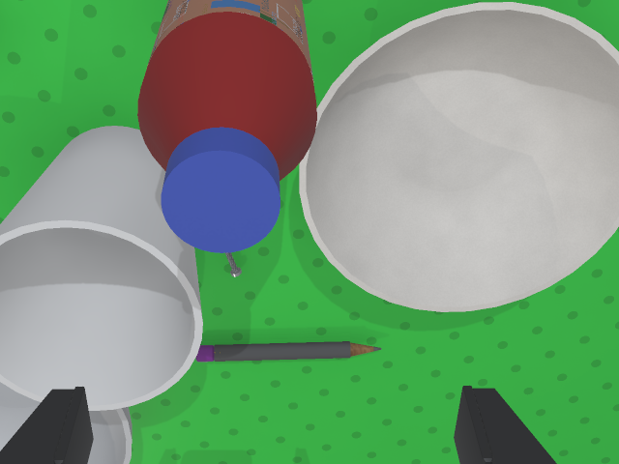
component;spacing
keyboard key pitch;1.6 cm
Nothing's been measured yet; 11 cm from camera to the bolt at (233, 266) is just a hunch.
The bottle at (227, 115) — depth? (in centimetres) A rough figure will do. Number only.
21
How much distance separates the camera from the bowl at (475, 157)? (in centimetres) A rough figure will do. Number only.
39
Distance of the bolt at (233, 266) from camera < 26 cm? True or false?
false
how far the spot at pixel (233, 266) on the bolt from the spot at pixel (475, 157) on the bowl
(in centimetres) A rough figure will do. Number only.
13
